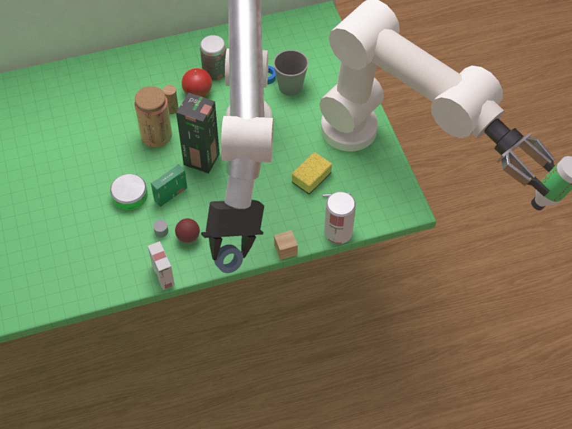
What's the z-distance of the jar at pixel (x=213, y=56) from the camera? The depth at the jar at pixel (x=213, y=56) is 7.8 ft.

Measured from the camera, the jar at pixel (x=213, y=56) is 7.8 ft away.

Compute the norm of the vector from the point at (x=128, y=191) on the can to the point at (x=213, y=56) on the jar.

Measured point to point, the point at (x=128, y=191) on the can and the point at (x=213, y=56) on the jar are 1.4 ft apart.

